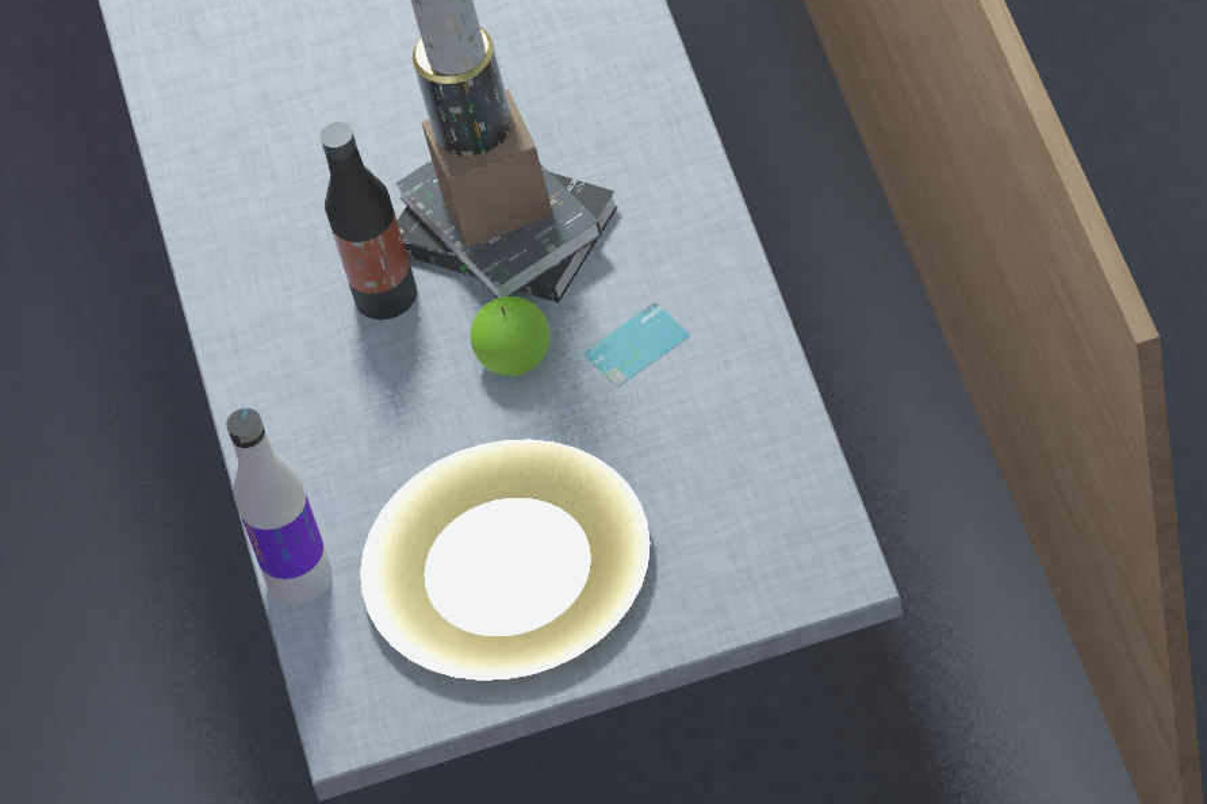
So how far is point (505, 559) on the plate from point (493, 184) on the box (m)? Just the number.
0.36

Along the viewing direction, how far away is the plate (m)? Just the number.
3.94

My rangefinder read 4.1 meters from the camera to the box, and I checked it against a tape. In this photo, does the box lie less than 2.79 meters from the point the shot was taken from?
no

